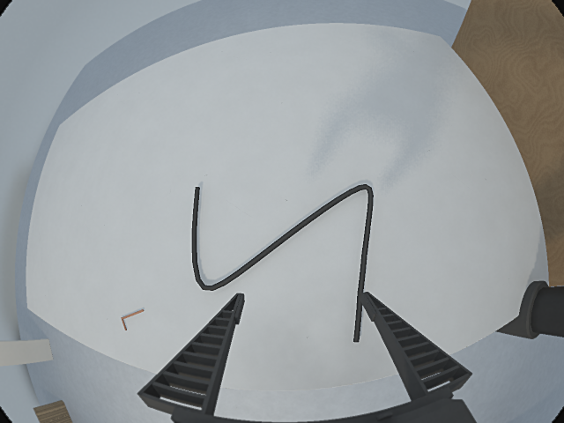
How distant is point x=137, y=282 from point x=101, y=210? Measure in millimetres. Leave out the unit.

147

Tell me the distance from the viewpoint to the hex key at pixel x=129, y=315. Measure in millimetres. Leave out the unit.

206

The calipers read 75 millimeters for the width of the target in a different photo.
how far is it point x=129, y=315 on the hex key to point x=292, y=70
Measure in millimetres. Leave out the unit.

424

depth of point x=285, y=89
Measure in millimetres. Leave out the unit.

272

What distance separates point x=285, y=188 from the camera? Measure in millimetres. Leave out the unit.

229

